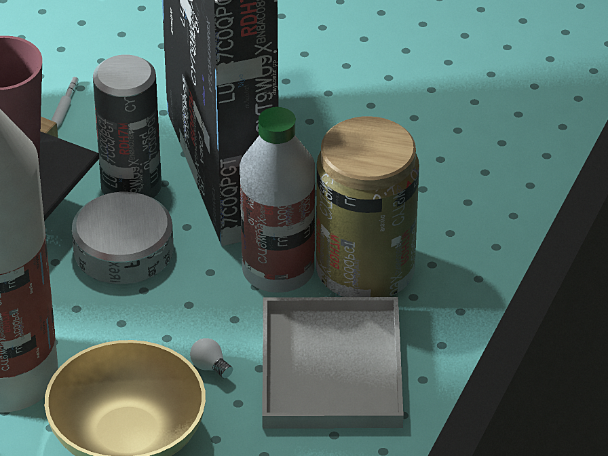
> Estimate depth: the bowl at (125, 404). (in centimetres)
206
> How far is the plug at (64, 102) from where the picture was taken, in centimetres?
231
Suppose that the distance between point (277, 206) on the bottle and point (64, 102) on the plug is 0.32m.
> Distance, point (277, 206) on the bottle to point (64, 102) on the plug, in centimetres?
32
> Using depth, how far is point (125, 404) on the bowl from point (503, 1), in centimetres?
62
